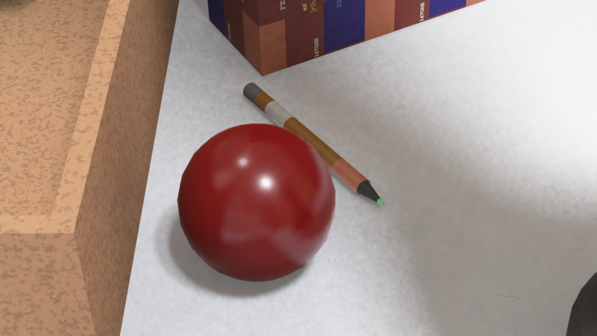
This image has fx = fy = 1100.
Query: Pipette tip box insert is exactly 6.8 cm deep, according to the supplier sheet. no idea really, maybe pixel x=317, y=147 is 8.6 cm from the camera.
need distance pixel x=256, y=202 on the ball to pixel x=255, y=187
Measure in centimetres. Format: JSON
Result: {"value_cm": 0.5}
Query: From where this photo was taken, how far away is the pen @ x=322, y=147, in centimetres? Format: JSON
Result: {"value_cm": 45.3}
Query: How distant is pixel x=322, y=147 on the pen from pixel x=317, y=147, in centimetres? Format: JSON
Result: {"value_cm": 0.2}
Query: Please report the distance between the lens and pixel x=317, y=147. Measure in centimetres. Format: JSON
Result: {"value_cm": 45.4}
